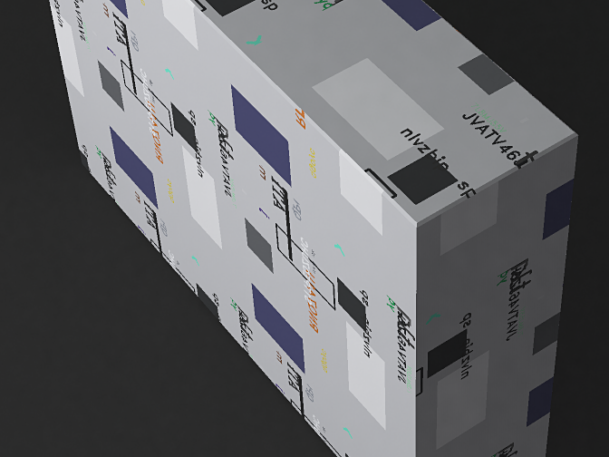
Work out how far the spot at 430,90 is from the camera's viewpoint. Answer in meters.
0.501 metres
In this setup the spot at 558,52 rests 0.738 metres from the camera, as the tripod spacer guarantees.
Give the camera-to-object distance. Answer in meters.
0.738 metres
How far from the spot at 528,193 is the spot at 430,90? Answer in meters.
0.04 metres
